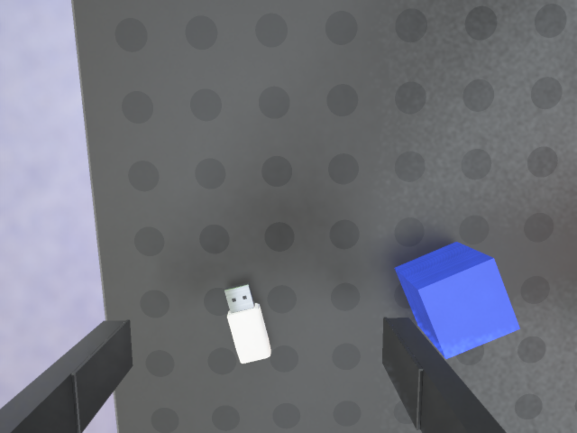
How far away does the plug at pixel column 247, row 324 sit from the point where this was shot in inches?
Looks like 7 inches.

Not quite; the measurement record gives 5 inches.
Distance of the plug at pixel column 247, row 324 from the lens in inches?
The depth is 5 inches.

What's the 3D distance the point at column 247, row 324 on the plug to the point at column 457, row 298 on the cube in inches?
Straight line: 3 inches.

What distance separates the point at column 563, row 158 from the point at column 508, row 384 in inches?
I get 3 inches.

